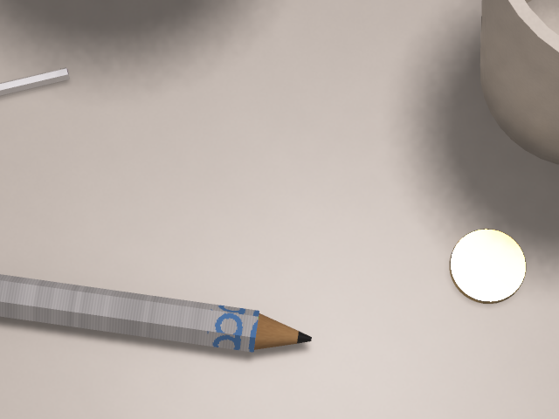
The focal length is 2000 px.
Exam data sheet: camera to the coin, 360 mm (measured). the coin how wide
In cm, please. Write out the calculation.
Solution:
Depth: about 36.0 cm (from the question)
Edges: (449, 266), (525, 266)
Apparent span = 525 - 449 = 76 px
True span = depth * apparent span / focal length = 36.0 * 76 / 2000 = 1.4 cm
